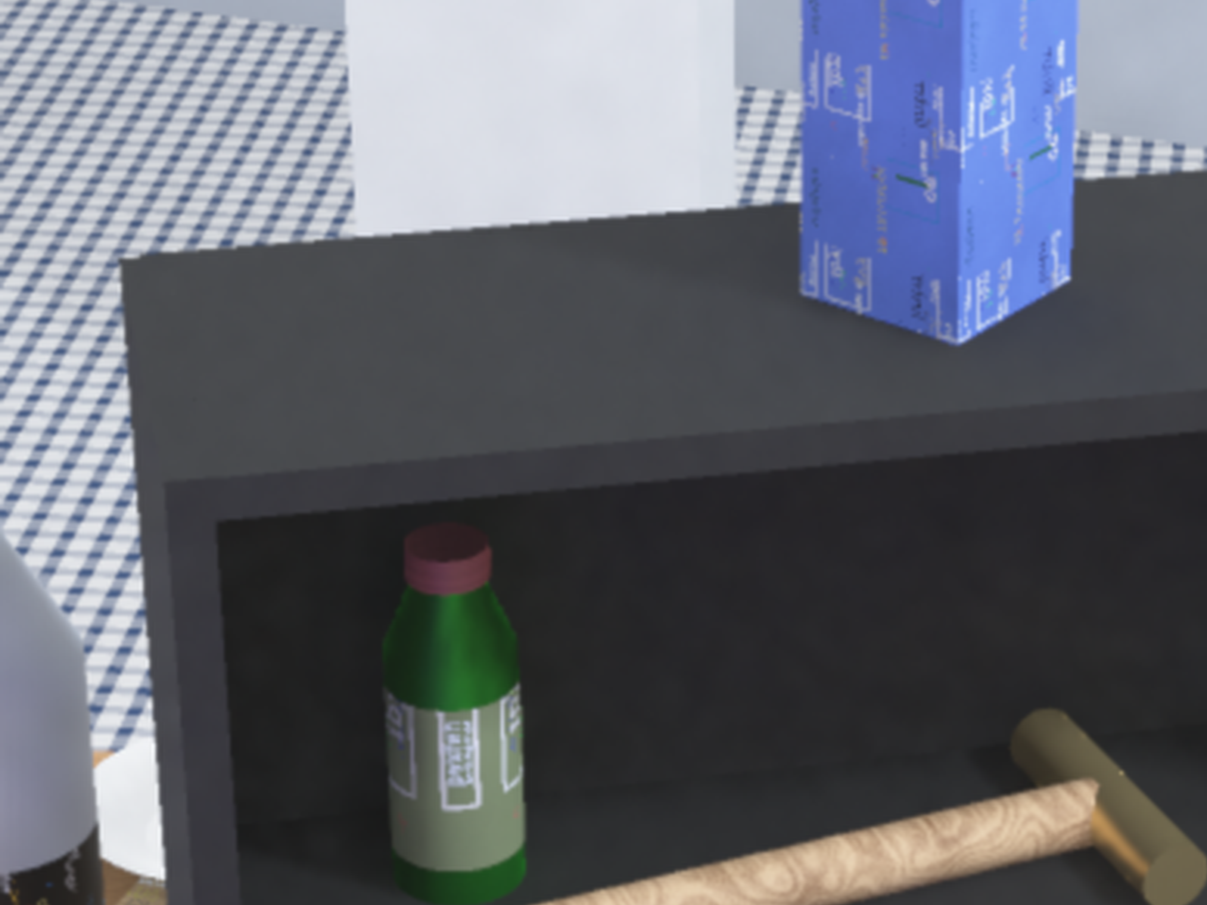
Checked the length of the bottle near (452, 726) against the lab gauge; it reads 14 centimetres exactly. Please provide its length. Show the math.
Actual span = 14.0 cm, as given
No estimate is needed, so the answer is 14.0 cm.
